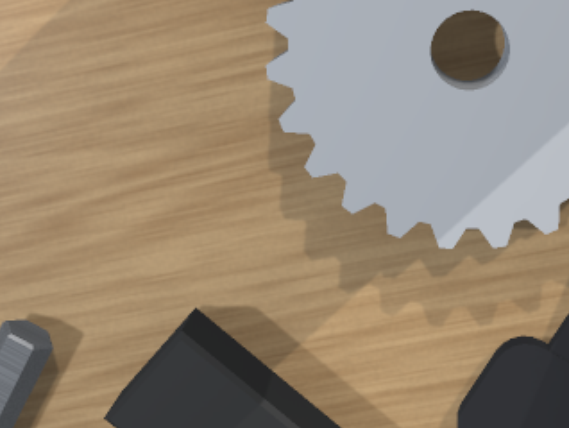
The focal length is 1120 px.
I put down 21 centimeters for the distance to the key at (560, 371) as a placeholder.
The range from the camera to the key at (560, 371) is 17 centimeters.
